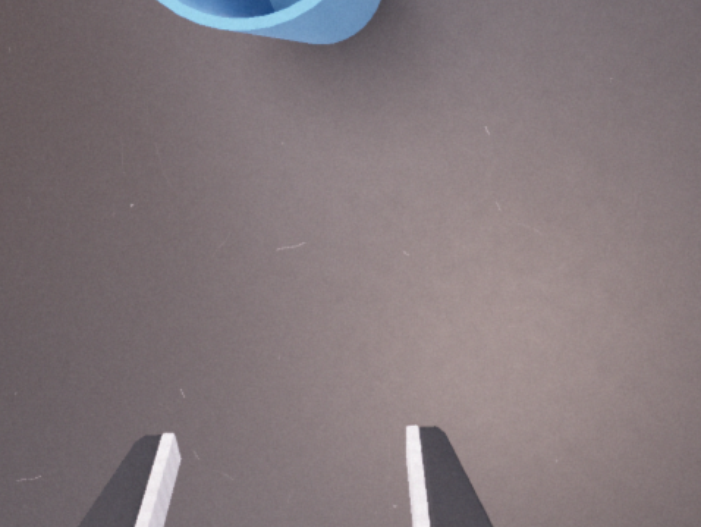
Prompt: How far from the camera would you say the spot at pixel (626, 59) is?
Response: around 264 millimetres

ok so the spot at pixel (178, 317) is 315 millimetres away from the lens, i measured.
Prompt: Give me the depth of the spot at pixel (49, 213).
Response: around 316 millimetres

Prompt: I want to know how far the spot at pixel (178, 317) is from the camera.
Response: 315 millimetres

